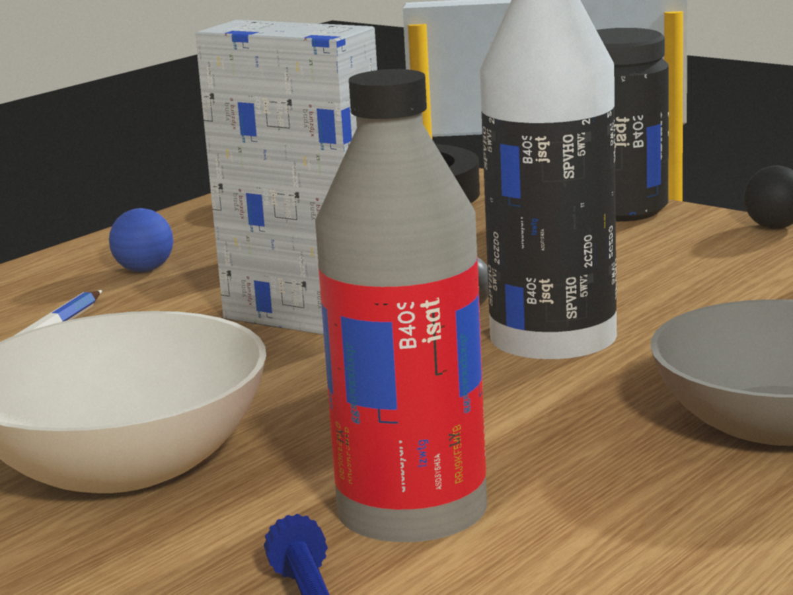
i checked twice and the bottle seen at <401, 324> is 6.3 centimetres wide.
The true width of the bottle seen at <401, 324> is 6.3 centimetres.
